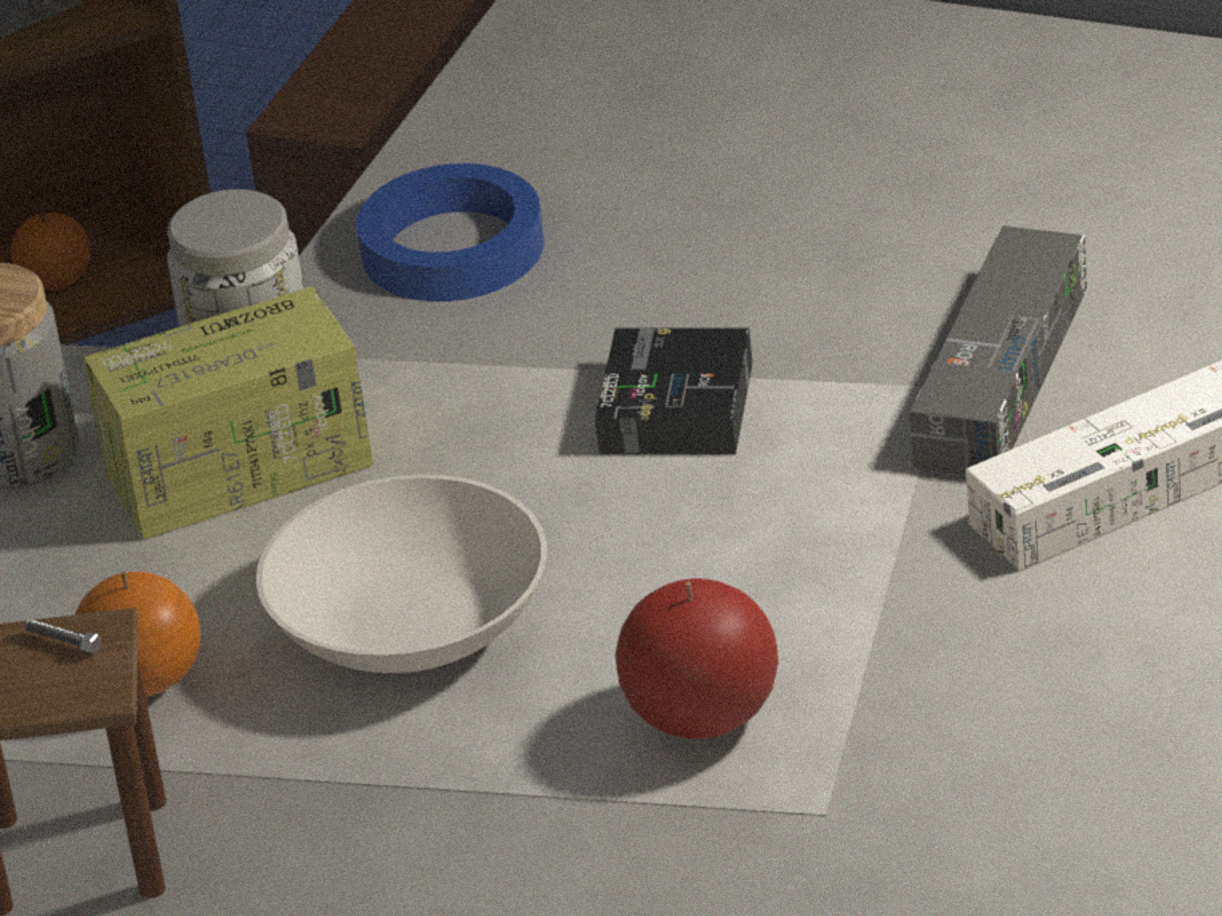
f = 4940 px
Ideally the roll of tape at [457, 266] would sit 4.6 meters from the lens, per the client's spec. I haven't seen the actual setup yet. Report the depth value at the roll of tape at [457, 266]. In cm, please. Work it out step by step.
Physical size ~ 10.3 cm
Opposite edges: (360, 243), (541, 221)
Apparent size = sqrt((541 - 360)**2 + (243 - 221)**2) = 182 px
Distance = focal length * physical size / apparent size = 4940 * 10.3 / 182 = 279.6 cm
